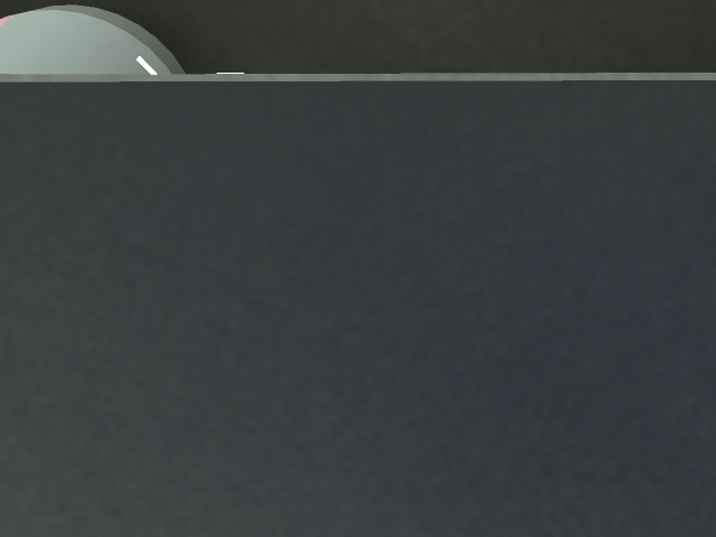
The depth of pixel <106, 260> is 350 millimeters.
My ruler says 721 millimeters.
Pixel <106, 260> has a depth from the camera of 721 millimeters.
